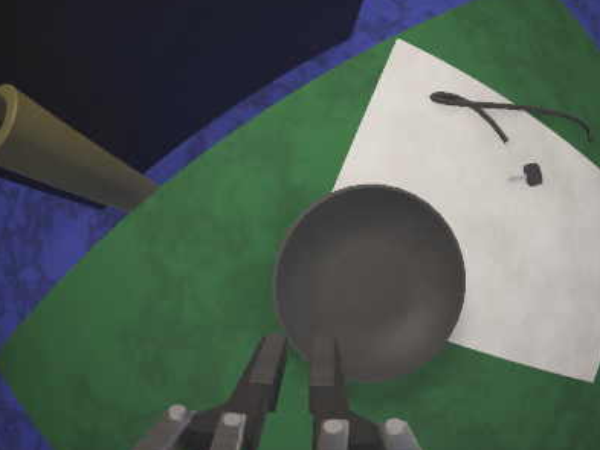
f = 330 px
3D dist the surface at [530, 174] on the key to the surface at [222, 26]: 616mm
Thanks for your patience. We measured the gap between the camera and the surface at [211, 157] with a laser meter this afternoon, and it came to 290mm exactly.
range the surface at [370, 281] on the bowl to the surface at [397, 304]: 33mm
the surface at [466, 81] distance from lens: 314mm
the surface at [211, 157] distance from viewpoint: 290mm
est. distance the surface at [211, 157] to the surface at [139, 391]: 230mm
